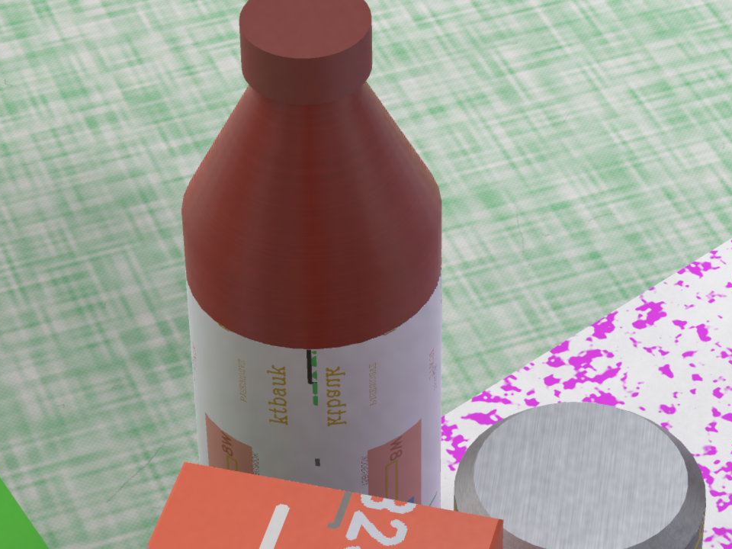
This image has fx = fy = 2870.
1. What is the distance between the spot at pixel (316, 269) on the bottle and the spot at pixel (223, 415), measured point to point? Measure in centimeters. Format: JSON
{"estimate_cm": 5.9}
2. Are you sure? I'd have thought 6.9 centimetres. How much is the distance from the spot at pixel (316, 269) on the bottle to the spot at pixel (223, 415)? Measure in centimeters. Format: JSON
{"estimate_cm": 5.9}
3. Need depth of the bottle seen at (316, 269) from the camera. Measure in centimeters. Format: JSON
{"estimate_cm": 65.8}
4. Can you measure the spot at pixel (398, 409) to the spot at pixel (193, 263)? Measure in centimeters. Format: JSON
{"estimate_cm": 6.2}
